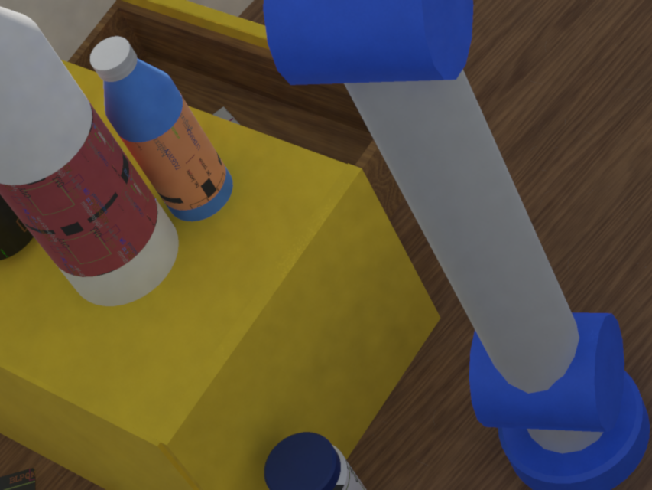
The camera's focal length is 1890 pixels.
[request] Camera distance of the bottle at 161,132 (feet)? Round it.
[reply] 4 ft
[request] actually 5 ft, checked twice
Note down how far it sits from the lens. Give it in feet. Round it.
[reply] 5 ft
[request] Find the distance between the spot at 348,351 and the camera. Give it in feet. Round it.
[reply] 5 ft
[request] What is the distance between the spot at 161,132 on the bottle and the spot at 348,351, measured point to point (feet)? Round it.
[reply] 1 ft
